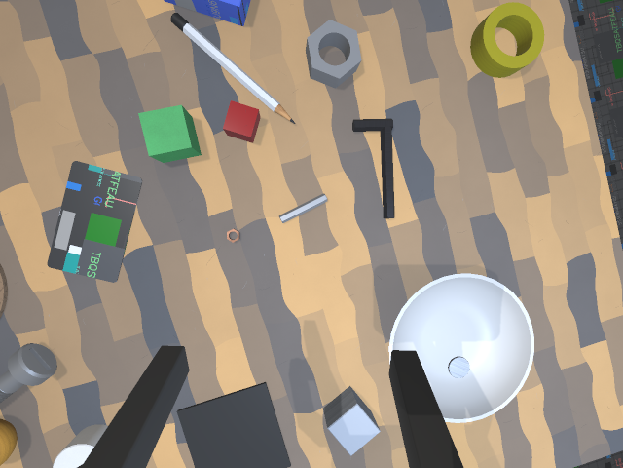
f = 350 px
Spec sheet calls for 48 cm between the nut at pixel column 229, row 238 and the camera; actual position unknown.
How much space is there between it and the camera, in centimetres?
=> That's 28 cm.
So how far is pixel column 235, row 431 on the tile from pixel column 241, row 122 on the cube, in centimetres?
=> That's roughly 24.8 cm.
